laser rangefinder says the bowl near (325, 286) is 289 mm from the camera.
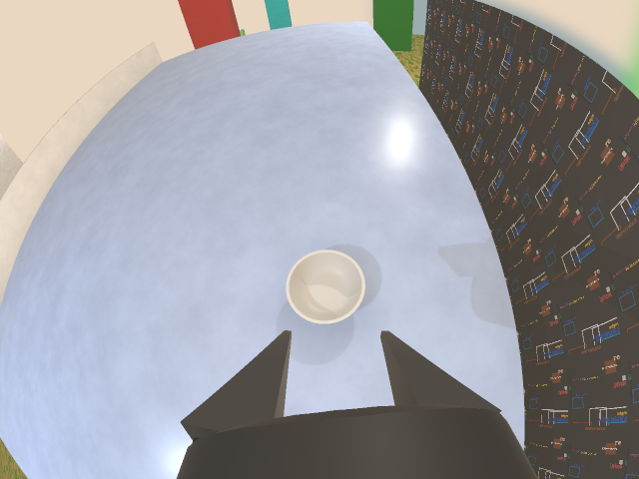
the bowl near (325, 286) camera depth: 289 mm
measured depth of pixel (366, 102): 499 mm
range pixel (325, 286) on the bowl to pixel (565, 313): 633 mm
